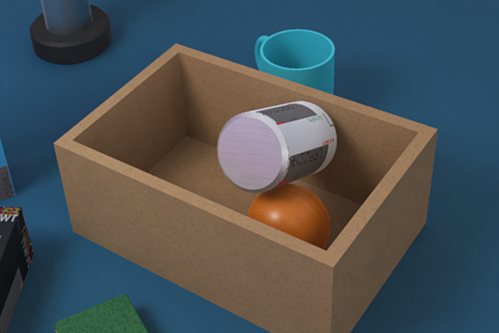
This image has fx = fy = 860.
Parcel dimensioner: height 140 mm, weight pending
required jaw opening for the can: 70 mm.
